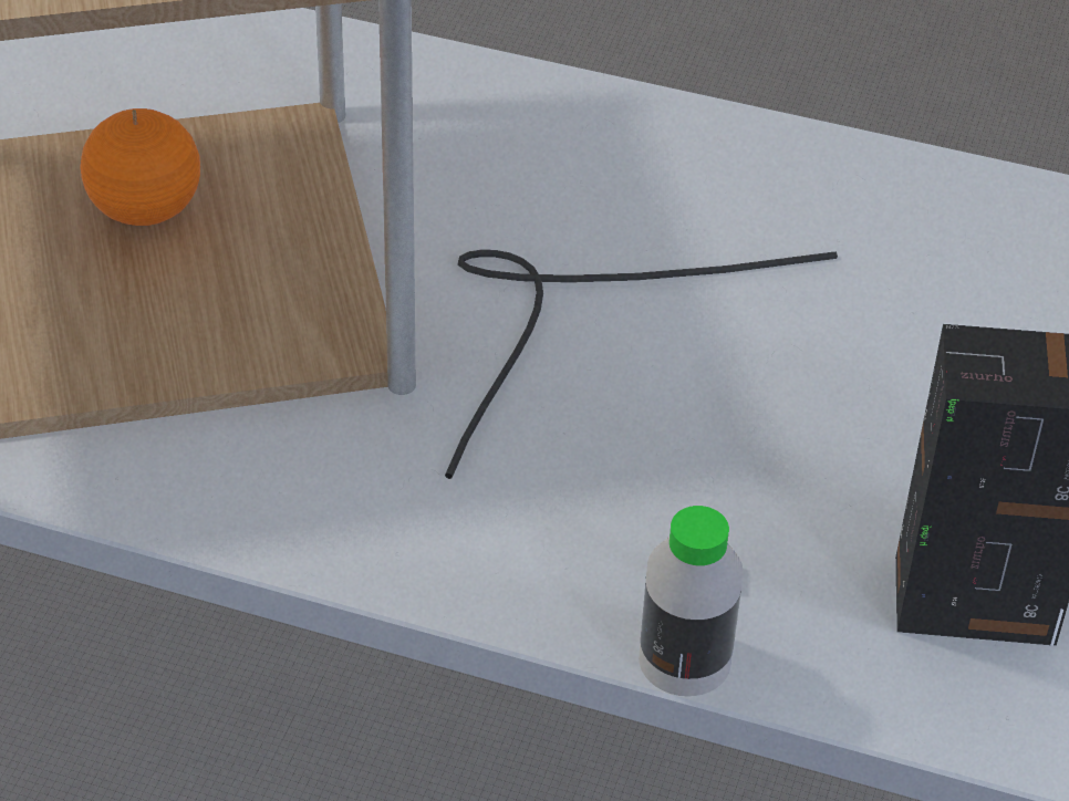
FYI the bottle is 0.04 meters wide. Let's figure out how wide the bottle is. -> 0.04 meters
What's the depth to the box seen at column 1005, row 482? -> 1.01 meters
